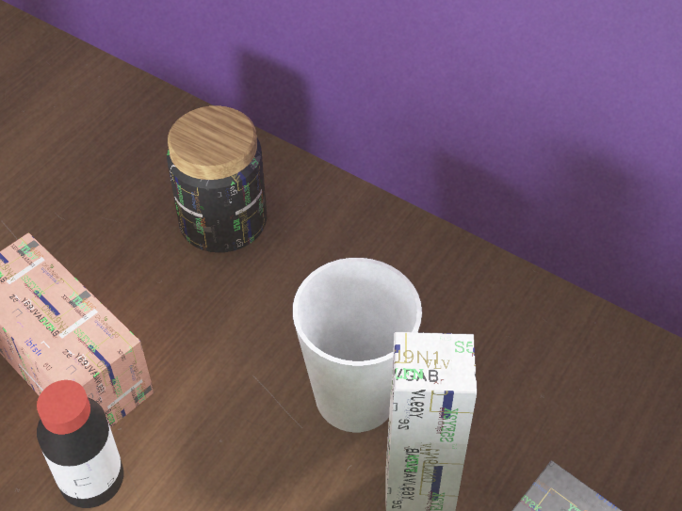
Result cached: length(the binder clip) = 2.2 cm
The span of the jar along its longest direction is 11.6 cm.
